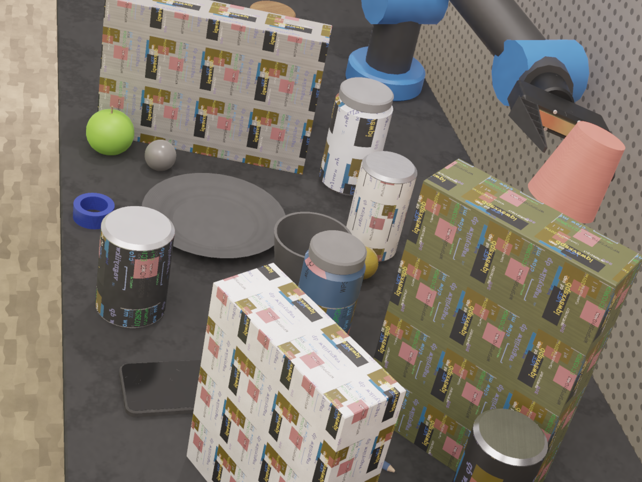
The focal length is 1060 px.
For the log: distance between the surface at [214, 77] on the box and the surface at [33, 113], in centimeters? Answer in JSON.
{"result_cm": 139.3}

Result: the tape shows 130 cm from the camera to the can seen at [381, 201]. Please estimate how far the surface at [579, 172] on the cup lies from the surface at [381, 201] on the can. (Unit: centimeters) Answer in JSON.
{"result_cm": 23.7}

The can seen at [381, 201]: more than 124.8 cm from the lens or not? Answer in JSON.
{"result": true}

